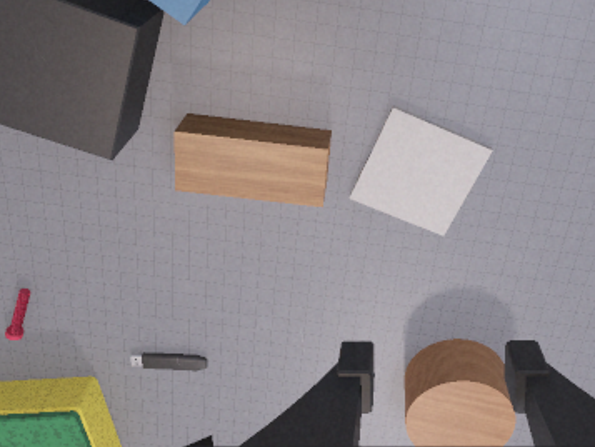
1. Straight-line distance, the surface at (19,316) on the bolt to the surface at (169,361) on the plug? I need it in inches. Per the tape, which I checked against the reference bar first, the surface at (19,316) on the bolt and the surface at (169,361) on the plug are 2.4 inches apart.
That's given as 2.4 inches.
